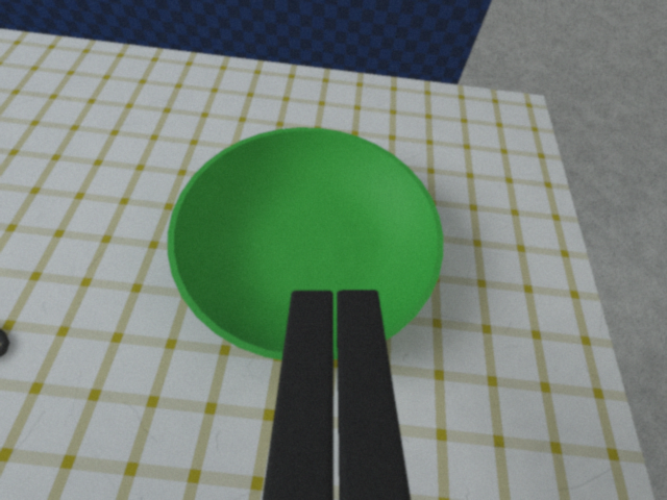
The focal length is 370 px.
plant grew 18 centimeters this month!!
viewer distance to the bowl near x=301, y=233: 20.1 centimeters.
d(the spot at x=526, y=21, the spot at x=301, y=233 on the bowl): 238.4 centimeters.
